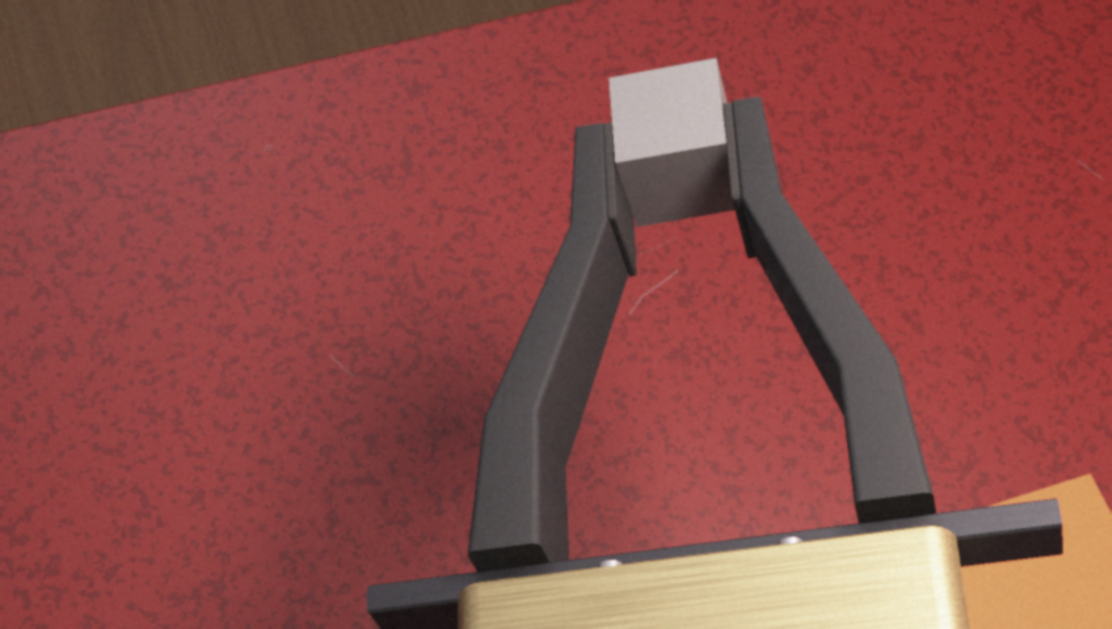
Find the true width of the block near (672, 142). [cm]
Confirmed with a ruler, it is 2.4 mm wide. That 2.4 mm doesn't fit this picture. I'd estimate 2.4 centimeters.
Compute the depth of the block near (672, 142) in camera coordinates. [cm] 41.3 centimeters
